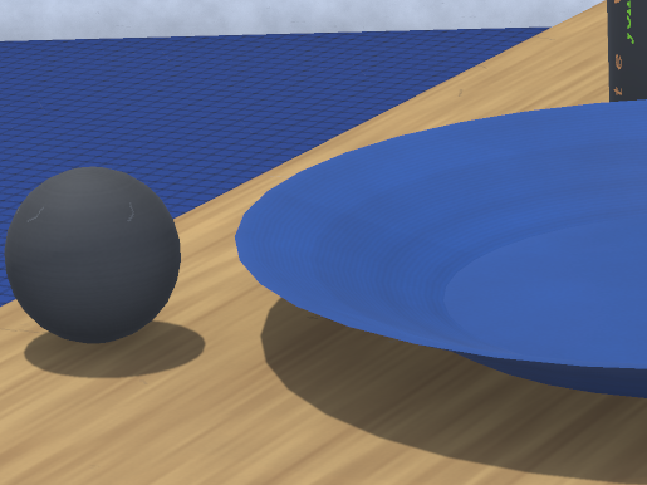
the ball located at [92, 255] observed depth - 73 cm.
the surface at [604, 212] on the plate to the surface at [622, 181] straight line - 1.5 cm.
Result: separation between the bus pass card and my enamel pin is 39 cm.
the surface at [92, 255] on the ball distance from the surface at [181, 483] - 8.4 cm.
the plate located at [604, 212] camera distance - 81.6 cm.
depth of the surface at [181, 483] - 66.3 cm.
